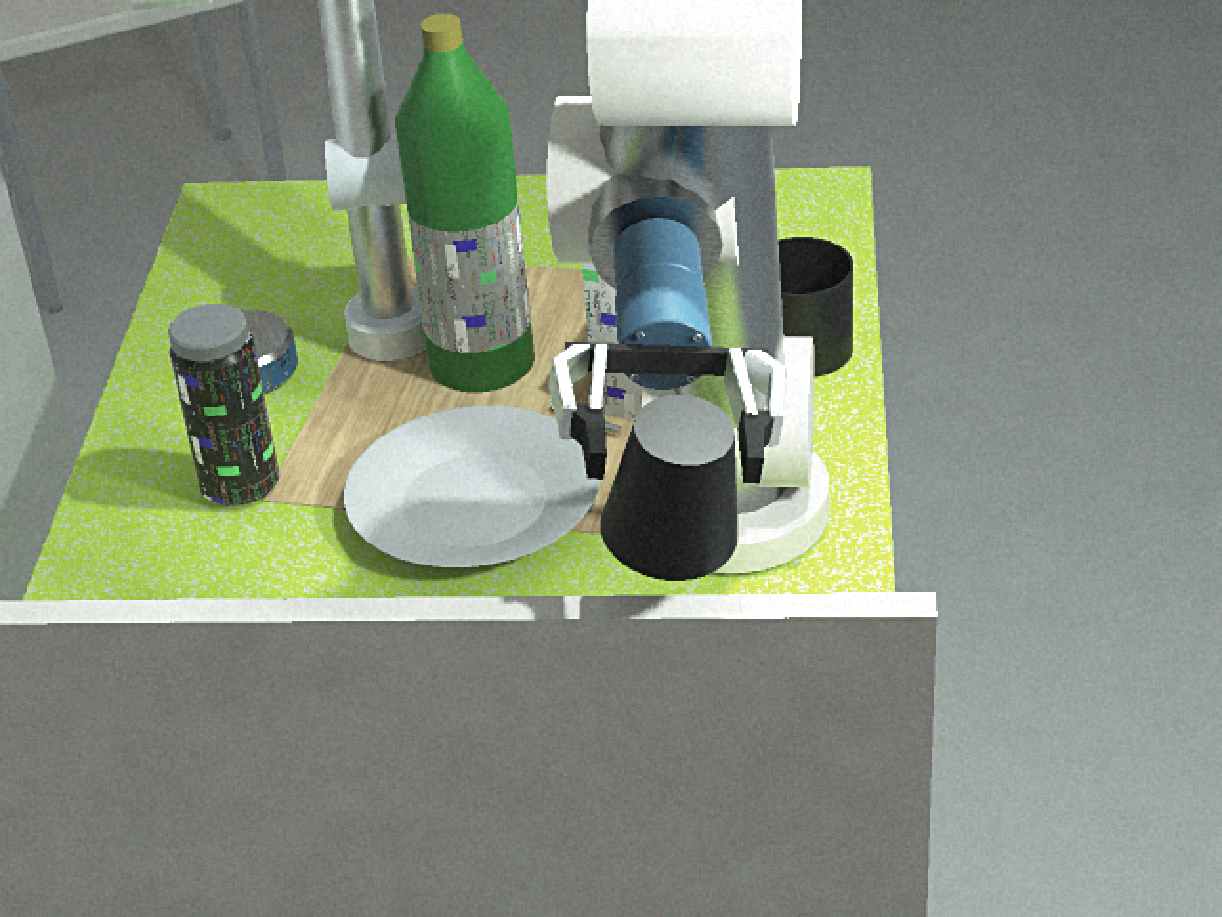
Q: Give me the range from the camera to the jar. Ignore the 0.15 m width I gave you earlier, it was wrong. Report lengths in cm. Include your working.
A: True size ≈ 6.1 cm
Opposite edges: (184, 413), (264, 395)
Apparent size = √((264 - 184)² + (413 - 395)²) = 82 px
Focal length ≈ 2290 px
Depth = focal length × true size / apparent size = 2290 × 6.1 / 82 = 170.4 cm
